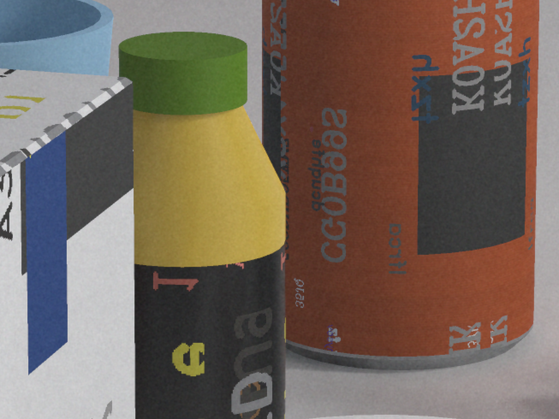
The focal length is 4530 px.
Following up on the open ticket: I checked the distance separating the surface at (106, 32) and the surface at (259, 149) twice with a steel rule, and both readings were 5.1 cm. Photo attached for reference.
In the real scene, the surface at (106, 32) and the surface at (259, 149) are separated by 5.1 cm, point to point.
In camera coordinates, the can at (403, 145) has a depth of 84.7 cm.
